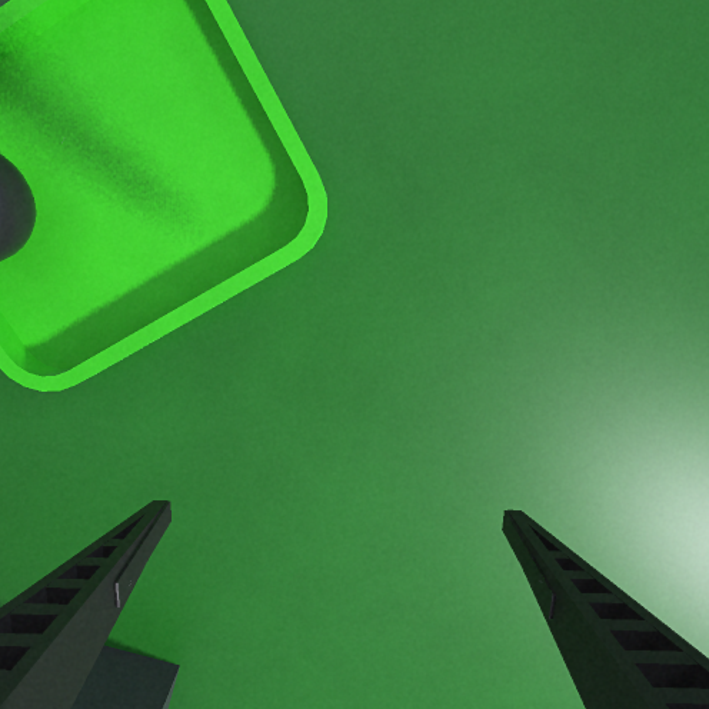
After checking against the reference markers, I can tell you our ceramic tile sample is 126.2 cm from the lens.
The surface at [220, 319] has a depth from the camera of 20.2 cm.
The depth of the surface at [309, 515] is 21.9 cm.
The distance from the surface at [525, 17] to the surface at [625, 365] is 12.8 cm.
